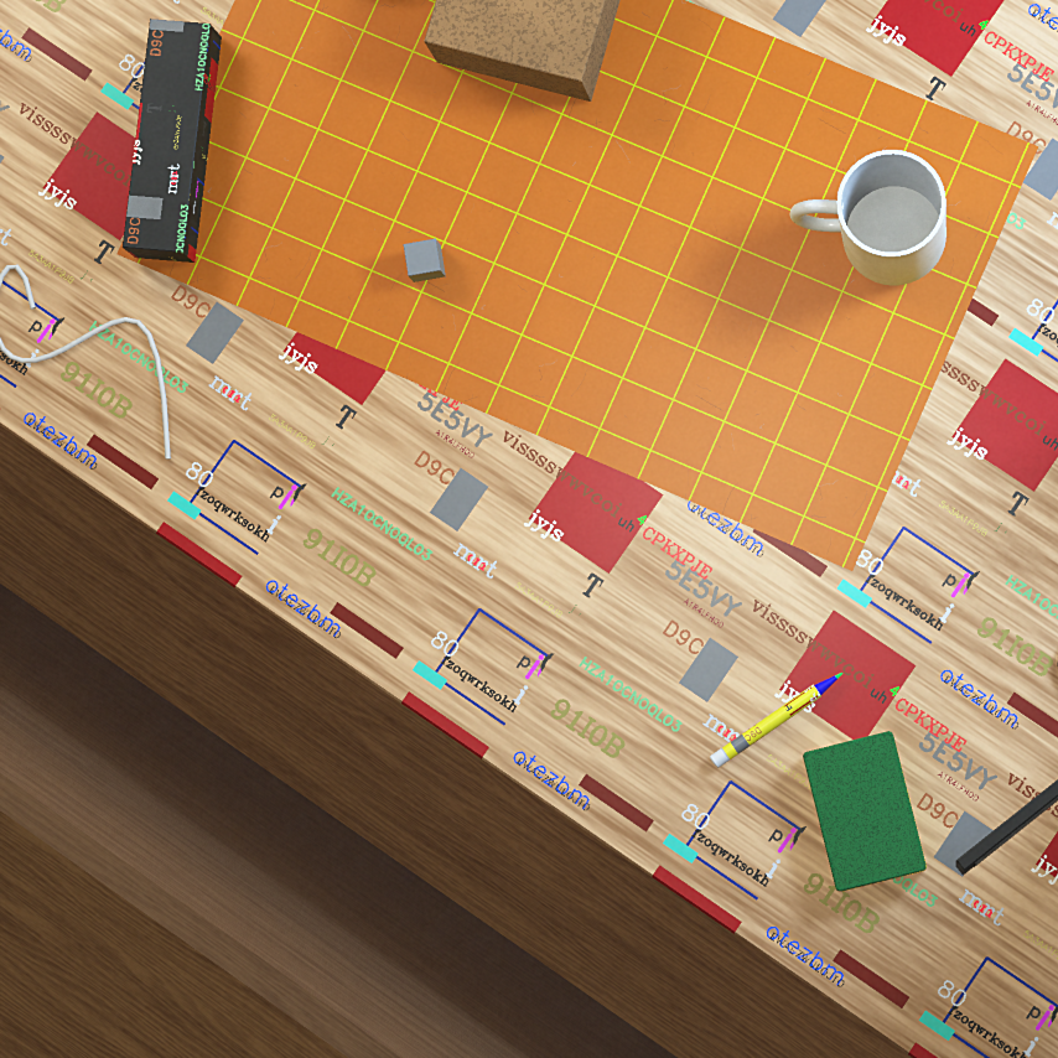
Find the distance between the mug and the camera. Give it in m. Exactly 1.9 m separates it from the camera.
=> 1.9 m
